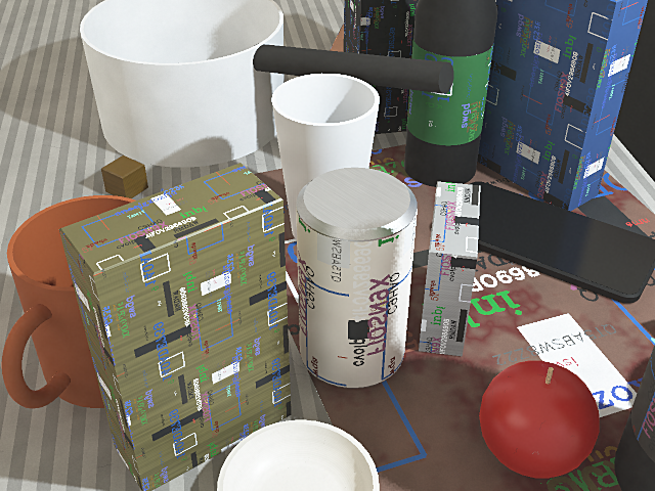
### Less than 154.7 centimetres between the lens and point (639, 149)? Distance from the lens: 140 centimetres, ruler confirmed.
yes

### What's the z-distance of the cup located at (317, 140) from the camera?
about 54.8 centimetres

